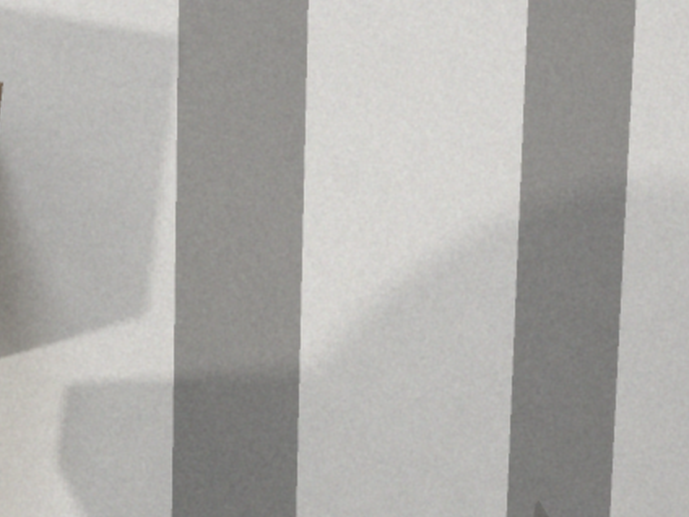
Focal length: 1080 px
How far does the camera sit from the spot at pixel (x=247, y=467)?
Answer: 6.6 inches
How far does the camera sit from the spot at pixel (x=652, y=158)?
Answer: 7.4 inches
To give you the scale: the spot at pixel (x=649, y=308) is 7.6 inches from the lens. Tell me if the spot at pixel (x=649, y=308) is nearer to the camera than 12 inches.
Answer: Yes
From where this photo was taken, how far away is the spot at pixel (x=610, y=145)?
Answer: 7.4 inches
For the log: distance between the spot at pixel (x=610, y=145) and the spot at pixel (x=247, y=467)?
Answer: 3.2 inches
